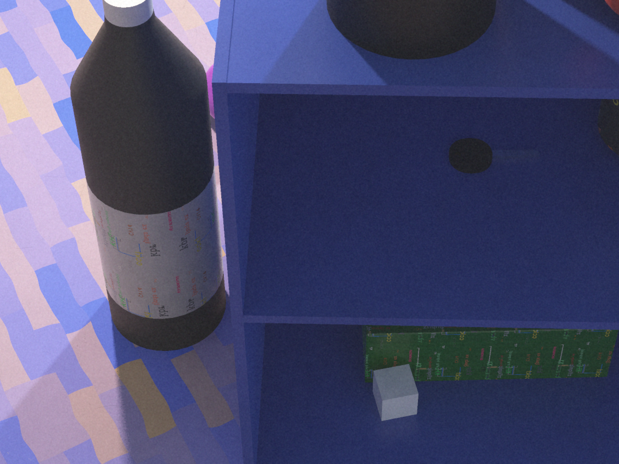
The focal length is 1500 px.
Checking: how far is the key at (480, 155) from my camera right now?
96.4 cm
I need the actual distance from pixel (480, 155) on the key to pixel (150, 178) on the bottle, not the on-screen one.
21.3 cm
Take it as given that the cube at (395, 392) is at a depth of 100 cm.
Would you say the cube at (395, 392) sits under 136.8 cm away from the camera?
Yes
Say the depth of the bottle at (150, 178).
92.4 cm
